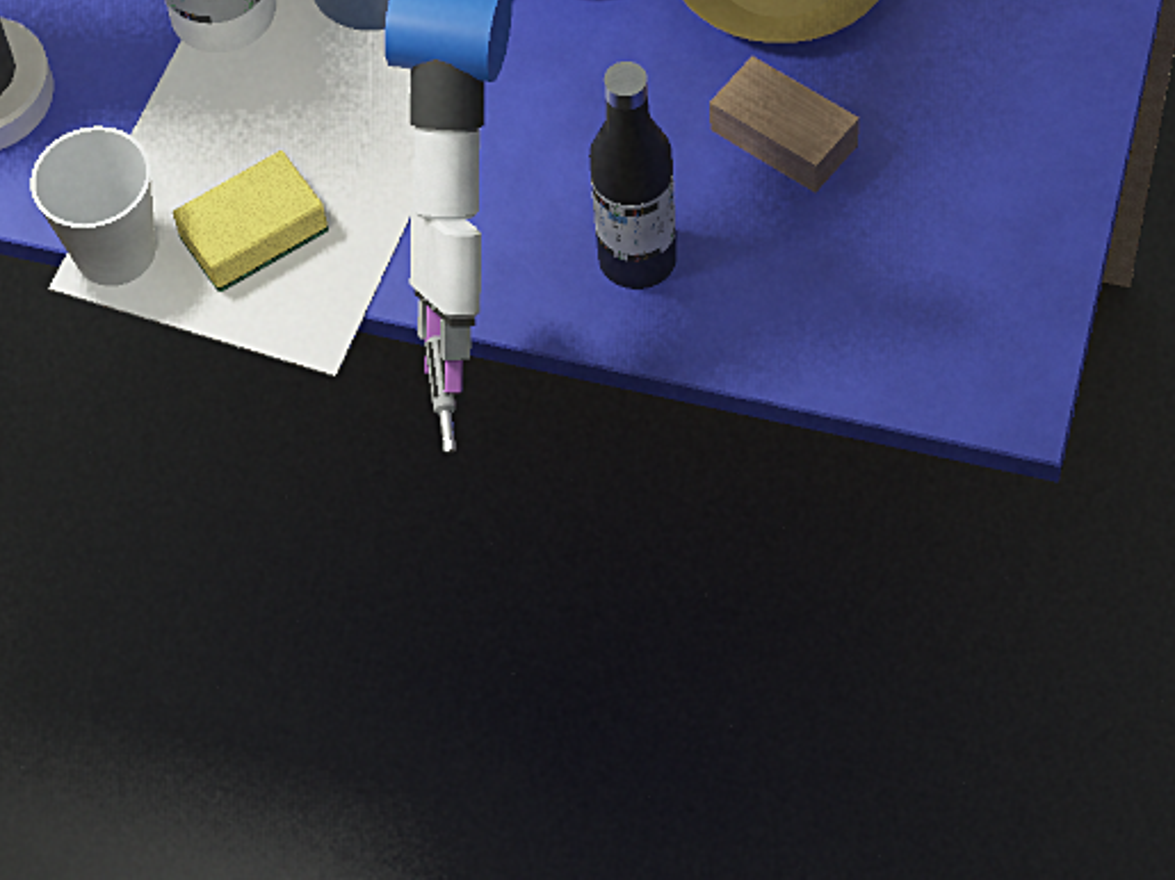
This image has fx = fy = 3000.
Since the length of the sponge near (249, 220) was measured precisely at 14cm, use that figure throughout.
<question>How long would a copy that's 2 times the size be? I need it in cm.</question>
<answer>28cm</answer>
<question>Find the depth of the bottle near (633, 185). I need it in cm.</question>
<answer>290cm</answer>
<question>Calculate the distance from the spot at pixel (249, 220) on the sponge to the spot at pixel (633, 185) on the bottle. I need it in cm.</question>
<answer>42cm</answer>
